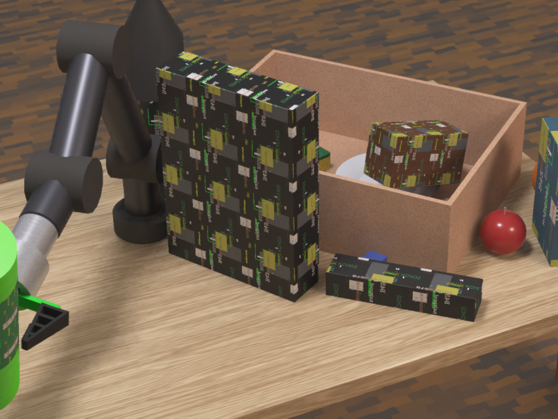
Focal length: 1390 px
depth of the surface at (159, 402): 1.6m
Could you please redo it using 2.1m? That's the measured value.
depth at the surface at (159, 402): 2.1m
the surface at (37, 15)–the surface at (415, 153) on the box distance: 3.5m
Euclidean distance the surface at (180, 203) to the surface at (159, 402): 0.4m
